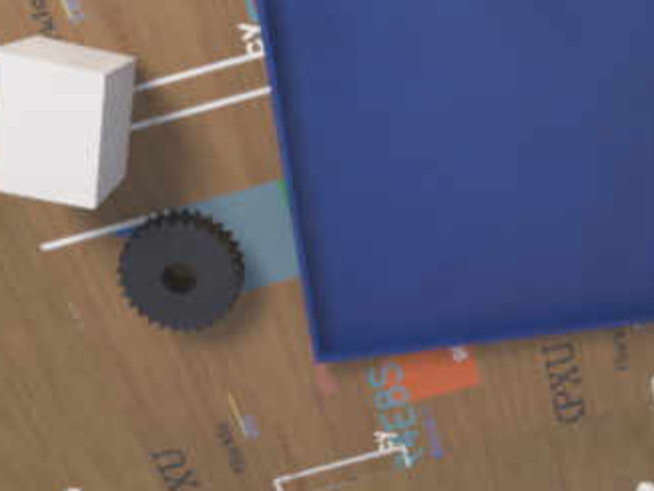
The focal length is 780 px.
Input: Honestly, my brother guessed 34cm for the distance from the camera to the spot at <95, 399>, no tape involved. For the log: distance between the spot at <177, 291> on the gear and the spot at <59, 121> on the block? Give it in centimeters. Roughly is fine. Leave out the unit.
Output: 9
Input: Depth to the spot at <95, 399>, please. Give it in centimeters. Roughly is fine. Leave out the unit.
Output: 130
